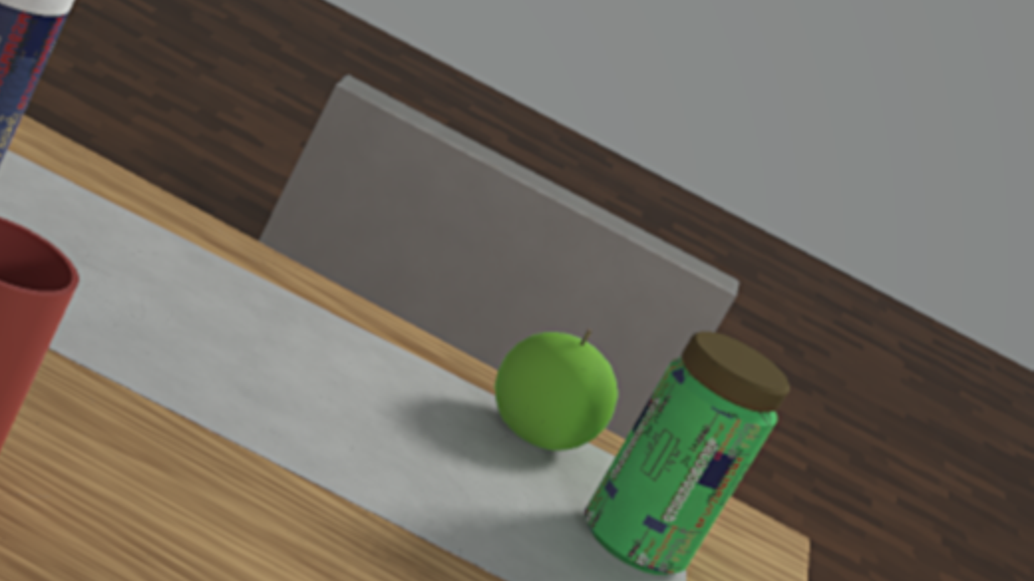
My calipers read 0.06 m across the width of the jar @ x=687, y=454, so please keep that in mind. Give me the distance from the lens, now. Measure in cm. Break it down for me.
True span ~ 6.0 cm (given)
Opposite edges: (635, 424), (736, 484)
Apparent span = sqrt((736 - 635)**2 + (484 - 424)**2) = 117 px
Focal length ~ 2350 px
Distance from the camera = focal length * true span / apparent span = 2350 * 6.0 / 117 = 120.5 cm
